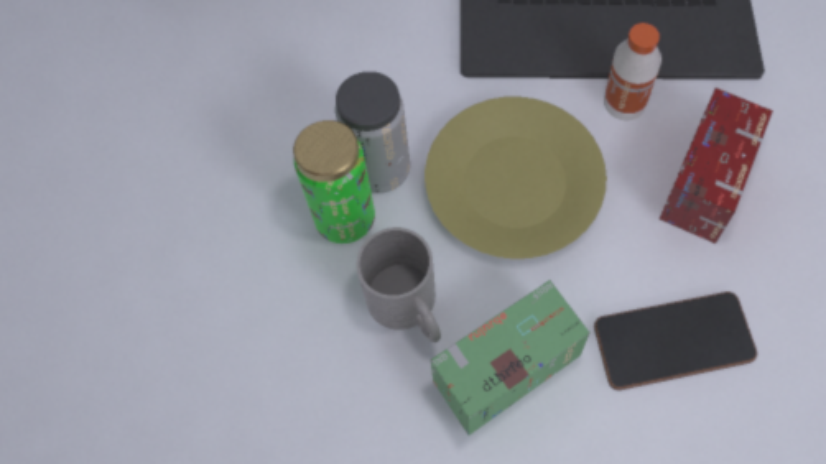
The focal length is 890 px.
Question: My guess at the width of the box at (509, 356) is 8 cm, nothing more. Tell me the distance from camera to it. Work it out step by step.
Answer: Actual size ~ 7.6 cm
Edges: (486, 324), (533, 389)
Size in the image = sqrt((533 - 486)**2 + (389 - 324)**2) = 80 px
Distance from the camera = focal length * actual size / size in the image = 890 * 7.6 / 80 = 84.5 cm
